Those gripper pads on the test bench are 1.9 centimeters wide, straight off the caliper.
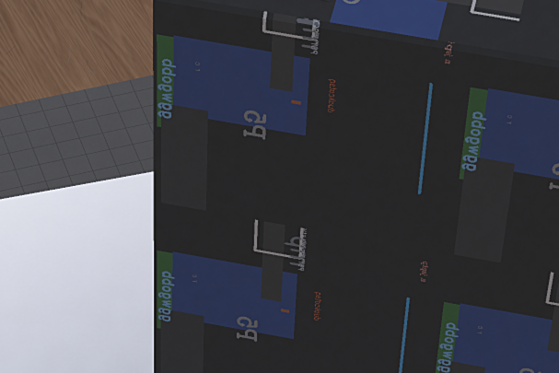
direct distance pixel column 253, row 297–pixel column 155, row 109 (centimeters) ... 4.5
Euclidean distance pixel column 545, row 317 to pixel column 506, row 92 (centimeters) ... 5.1
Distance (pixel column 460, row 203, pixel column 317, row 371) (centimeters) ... 5.4
